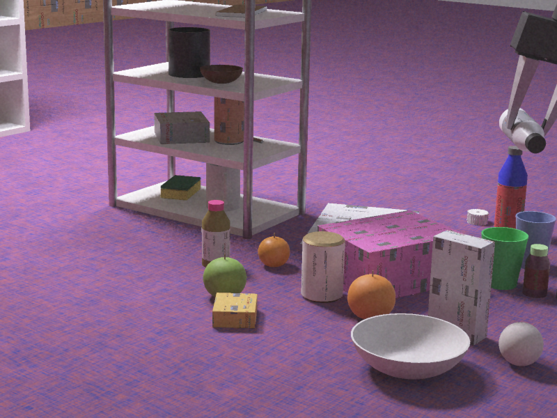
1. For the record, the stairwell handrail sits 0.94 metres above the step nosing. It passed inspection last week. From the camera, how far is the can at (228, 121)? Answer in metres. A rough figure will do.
2.2
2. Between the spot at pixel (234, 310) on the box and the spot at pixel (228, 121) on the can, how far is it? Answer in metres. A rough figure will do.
0.6
